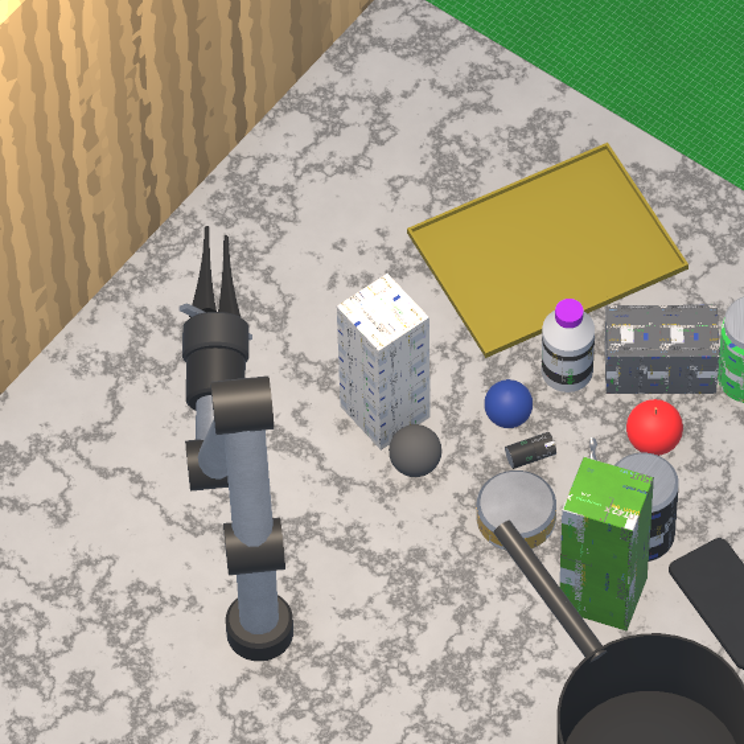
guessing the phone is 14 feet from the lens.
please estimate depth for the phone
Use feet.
17 feet
